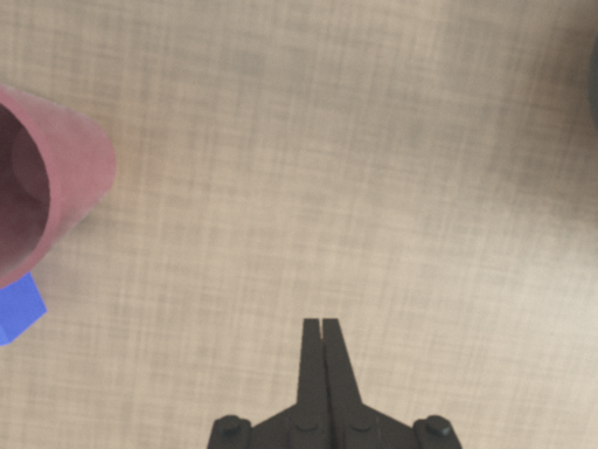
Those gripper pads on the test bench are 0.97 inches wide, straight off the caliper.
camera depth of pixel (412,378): 9.4 inches
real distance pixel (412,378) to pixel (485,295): 2.2 inches
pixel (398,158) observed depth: 8.4 inches
